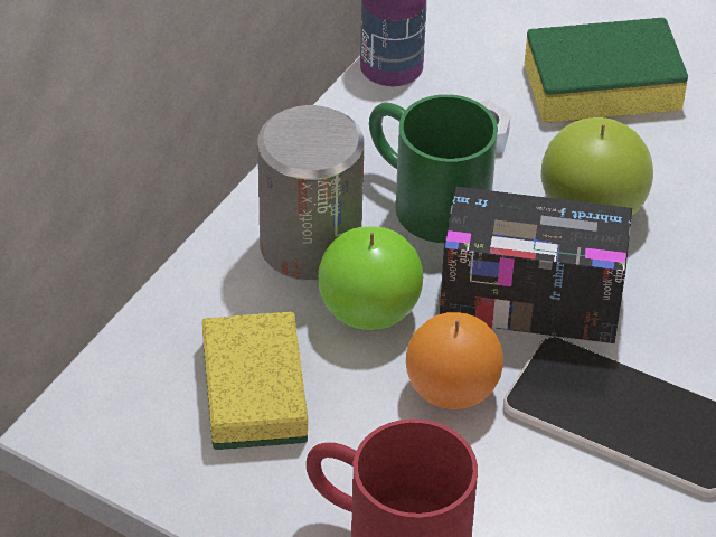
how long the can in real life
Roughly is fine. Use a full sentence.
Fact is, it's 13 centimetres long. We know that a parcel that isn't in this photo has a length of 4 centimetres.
The span of the can along its longest direction is 13 centimetres.
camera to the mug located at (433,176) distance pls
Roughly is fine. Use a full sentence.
The mug located at (433,176) sits 163 centimetres from the camera.
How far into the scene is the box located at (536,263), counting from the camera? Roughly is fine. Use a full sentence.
The distance from the camera to the box located at (536,263) is 156 centimetres.
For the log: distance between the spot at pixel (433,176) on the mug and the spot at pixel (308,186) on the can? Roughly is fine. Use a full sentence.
The straight-line distance between the spot at pixel (433,176) on the mug and the spot at pixel (308,186) on the can is 11 centimetres.
